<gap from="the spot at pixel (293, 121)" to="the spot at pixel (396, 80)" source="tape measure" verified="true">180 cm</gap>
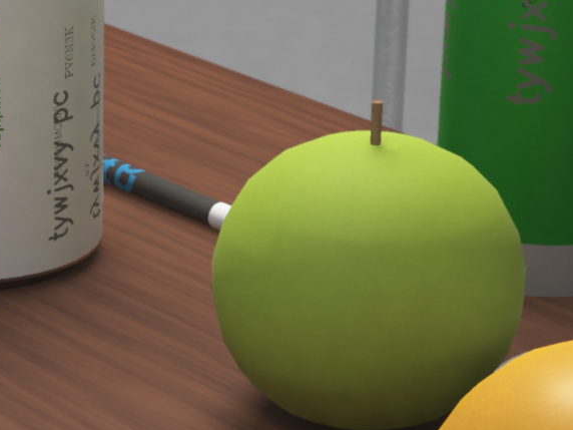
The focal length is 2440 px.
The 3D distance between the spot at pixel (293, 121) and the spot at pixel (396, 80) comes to 180 cm.
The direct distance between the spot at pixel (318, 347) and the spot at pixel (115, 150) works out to 31.7 cm.
